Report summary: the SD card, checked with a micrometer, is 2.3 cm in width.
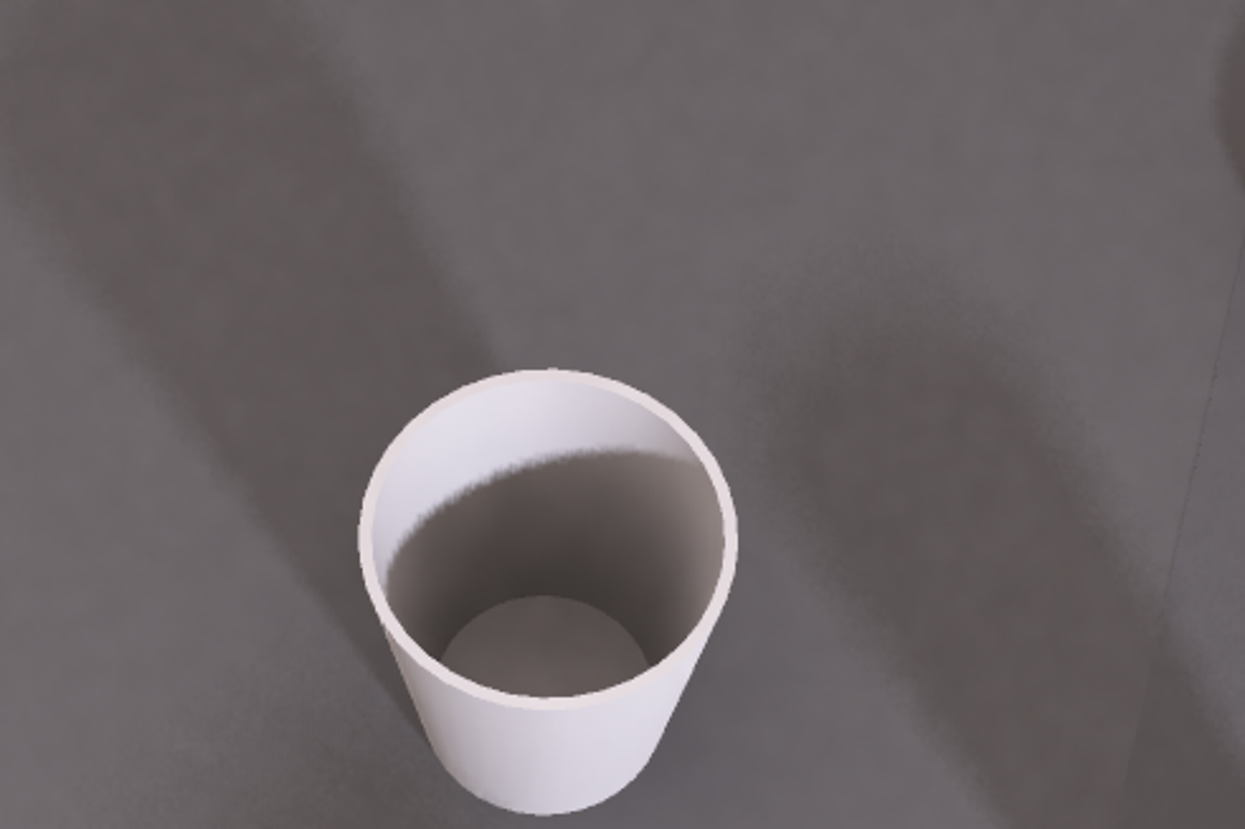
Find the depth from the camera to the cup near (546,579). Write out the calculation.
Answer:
True span ~ 8.6 cm
Edge pixels: (363, 500), (695, 659)
Apparent span = sqrt((695 - 363)**2 + (659 - 500)**2) = 368 px
Focal length ~ 4110 px
Depth = focal length * true span / apparent span = 4110 * 8.6 / 368 = 96.0 cm
